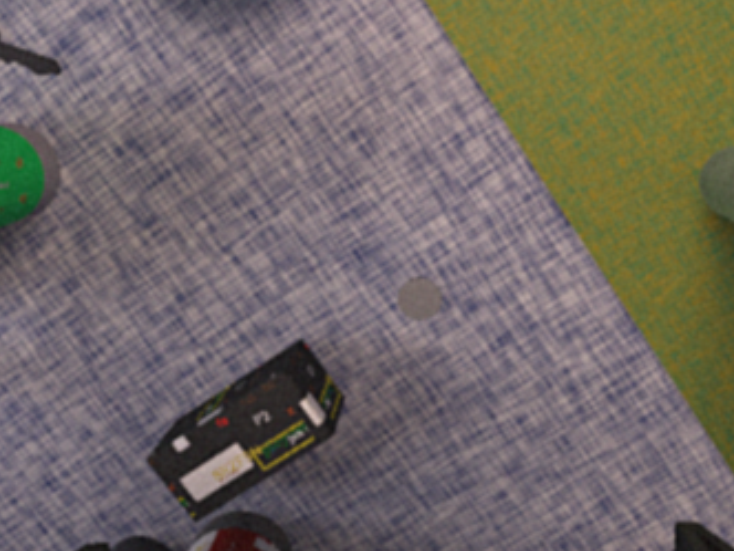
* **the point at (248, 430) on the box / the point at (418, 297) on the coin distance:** 0.093 m
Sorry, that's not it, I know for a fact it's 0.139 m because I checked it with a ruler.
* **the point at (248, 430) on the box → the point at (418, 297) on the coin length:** 0.139 m
